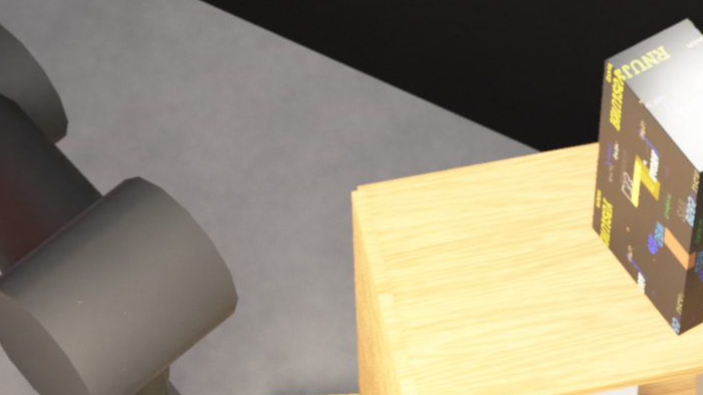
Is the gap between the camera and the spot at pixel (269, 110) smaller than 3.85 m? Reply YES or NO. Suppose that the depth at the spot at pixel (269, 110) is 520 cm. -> NO
